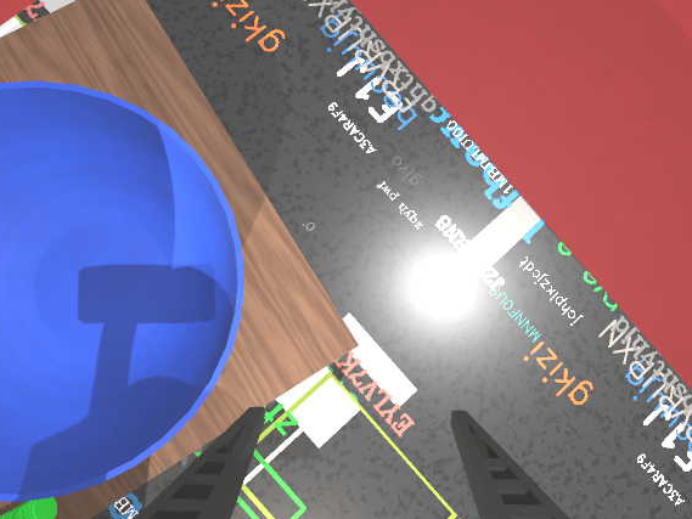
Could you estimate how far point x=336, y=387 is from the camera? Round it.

9 in

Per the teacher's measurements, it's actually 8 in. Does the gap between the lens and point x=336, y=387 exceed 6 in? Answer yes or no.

yes

